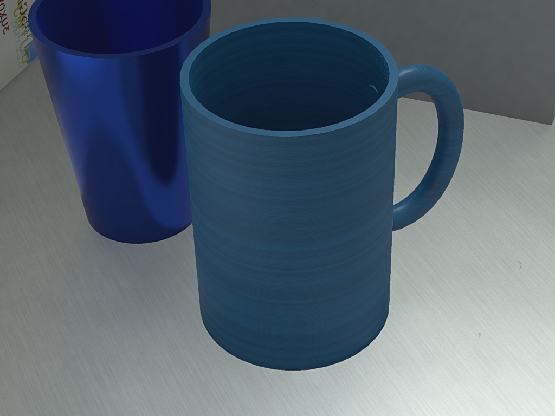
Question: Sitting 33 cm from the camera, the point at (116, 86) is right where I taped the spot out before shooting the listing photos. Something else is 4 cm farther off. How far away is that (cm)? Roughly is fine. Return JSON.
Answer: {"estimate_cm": 37}

